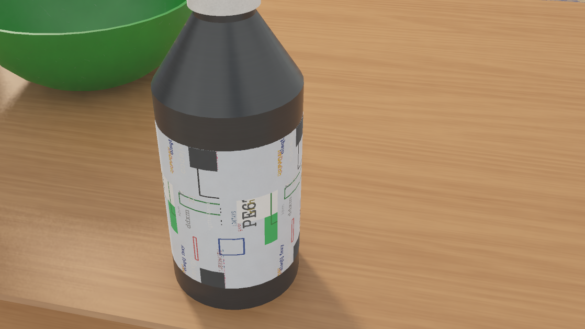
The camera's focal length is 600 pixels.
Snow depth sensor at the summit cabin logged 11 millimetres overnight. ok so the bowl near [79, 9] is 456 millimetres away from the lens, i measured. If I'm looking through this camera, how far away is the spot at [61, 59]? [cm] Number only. 34
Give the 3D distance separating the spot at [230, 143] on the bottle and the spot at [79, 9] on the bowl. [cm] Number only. 31.6
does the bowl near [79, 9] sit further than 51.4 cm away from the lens nope
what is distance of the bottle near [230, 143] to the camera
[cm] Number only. 19.8
